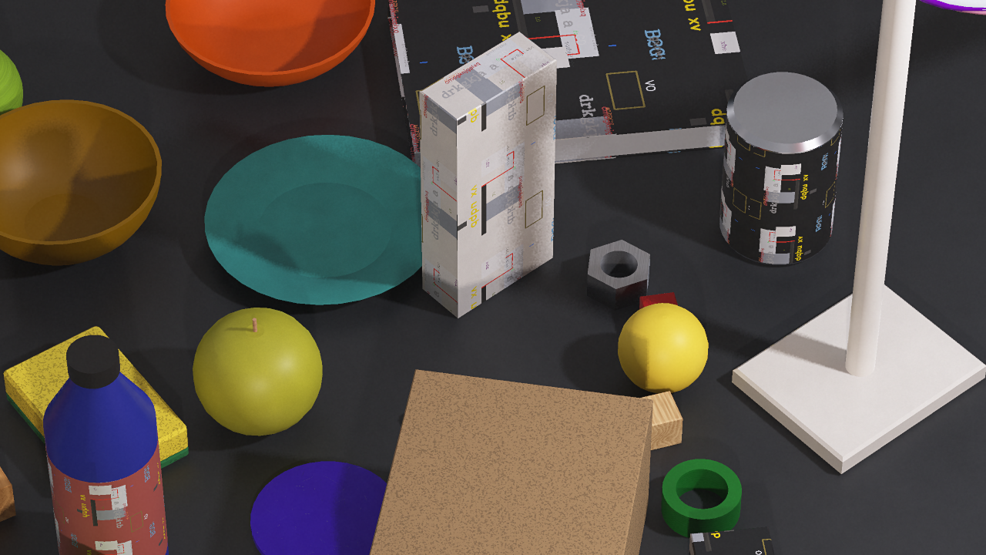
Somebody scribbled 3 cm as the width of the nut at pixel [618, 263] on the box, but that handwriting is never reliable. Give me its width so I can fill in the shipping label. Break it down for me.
Distance: about 242.7 cm
Edges: (587, 272), (647, 277)
Size in the image = sqrt((647 - 587)^2 + (277 - 272)^2) = 60 px
Focal length: about 3780 px
Actual size = distance * size in the image / focal length = 242.7 * 60 / 3780 = 3.9 cm
